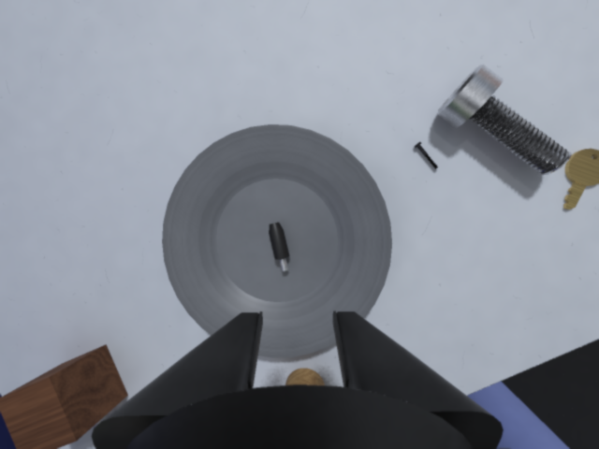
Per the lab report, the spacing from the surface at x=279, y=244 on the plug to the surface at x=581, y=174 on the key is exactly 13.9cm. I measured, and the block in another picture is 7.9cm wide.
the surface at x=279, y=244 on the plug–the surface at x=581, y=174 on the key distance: 13.9cm.
